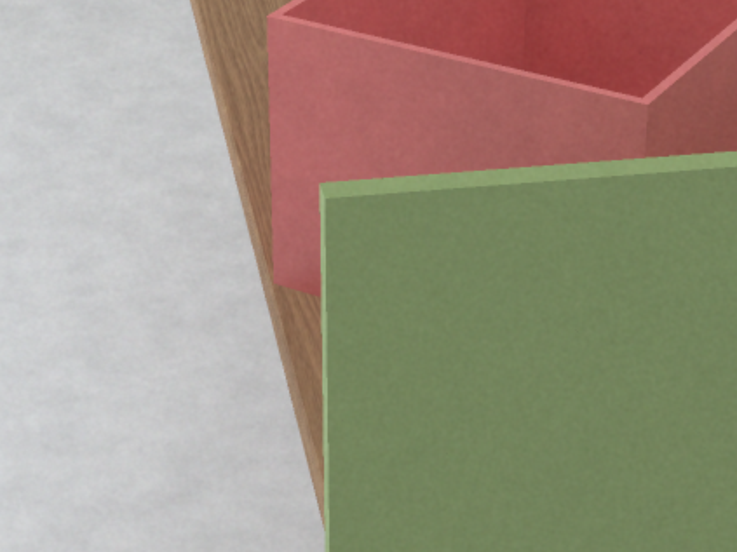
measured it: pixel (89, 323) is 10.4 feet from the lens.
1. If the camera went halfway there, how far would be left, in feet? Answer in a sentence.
That would be 5.2 feet.
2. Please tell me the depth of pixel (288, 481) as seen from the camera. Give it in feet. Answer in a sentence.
The z-distance from the camera to pixel (288, 481) is 9.3 feet.
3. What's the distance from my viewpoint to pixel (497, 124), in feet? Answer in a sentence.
Pixel (497, 124) is at a depth of 5.4 feet.
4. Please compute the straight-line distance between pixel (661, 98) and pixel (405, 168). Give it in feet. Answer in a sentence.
Measured point to point, pixel (661, 98) and pixel (405, 168) are 0.7 feet apart.
